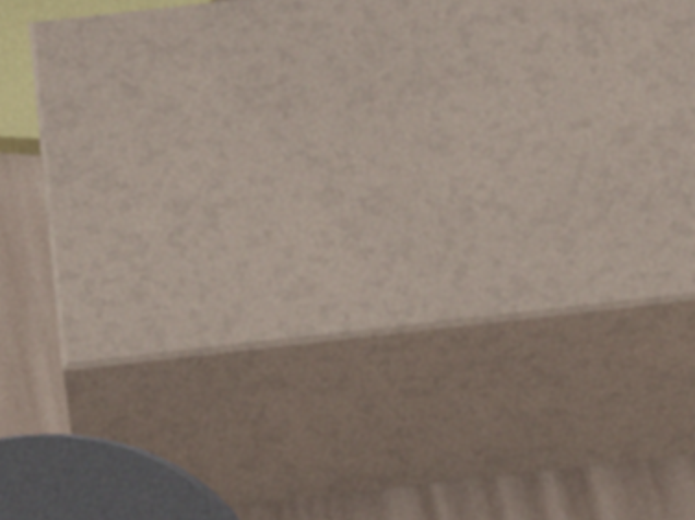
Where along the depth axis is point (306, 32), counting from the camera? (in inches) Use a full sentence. Point (306, 32) sits 30.4 in from the camera.
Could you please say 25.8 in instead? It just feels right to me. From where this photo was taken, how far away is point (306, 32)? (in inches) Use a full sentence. Seen from the camera, point (306, 32) lies at a depth of 30.4 in.
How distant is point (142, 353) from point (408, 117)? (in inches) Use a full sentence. A string stretched from point (408, 117) to point (142, 353) would measure 2.3 in.
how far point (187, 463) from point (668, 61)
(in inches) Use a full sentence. In the real scene, point (187, 463) and point (668, 61) are separated by 3.8 in, point to point.
